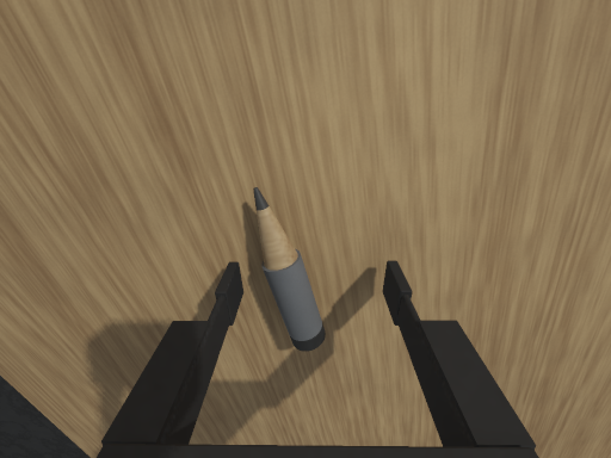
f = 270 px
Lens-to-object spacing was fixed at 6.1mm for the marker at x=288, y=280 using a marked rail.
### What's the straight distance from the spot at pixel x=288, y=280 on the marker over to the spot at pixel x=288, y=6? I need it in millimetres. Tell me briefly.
approx 102mm

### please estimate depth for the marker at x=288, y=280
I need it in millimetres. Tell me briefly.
Roughly 118mm. The 6.1mm figure must have the wrong number or unit.

